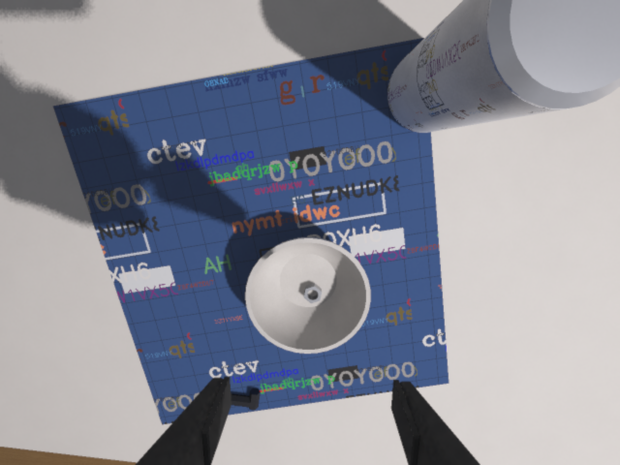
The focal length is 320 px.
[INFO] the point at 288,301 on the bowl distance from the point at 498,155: 8 inches
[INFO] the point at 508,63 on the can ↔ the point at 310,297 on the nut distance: 8 inches
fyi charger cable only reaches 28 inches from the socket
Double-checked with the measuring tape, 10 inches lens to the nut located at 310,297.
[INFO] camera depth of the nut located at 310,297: 10 inches
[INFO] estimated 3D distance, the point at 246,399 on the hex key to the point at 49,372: 7 inches
